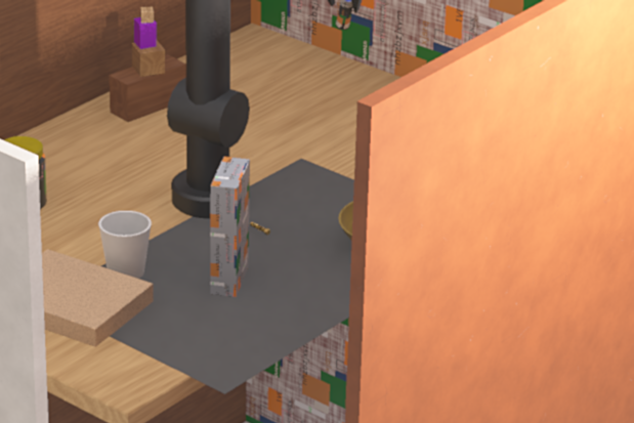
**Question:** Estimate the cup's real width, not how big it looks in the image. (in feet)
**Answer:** 0.2 feet

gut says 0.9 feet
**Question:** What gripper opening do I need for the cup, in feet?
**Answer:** 0.2 feet

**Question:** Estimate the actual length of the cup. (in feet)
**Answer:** 0.3 feet

